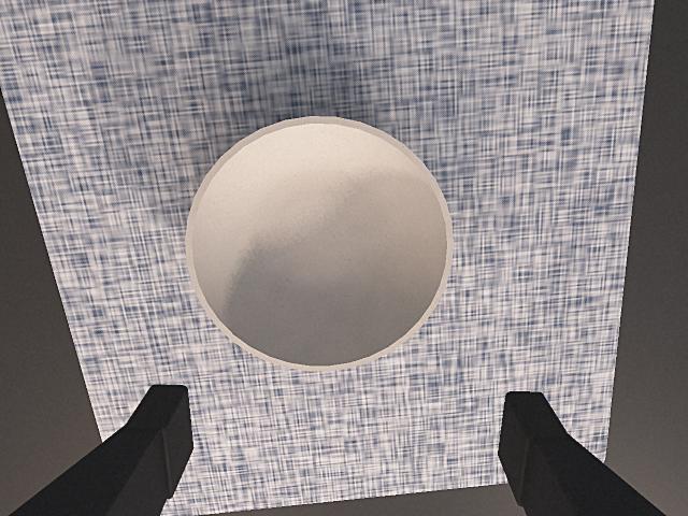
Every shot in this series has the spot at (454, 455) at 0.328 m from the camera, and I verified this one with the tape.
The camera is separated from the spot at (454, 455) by 0.328 m.
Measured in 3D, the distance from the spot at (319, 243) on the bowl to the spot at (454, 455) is 0.169 m.
